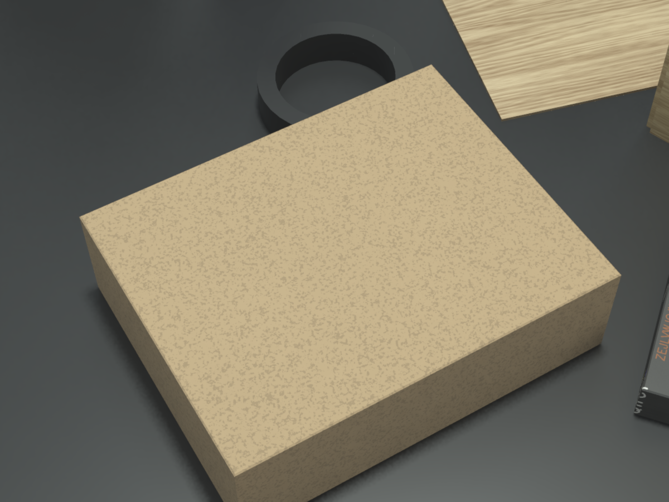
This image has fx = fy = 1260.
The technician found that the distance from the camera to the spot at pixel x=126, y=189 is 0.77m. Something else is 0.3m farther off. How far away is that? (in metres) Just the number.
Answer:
1.07
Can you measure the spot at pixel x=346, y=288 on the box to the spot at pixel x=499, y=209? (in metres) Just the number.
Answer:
0.097
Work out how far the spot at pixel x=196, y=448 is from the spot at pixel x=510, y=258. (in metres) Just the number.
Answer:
0.19
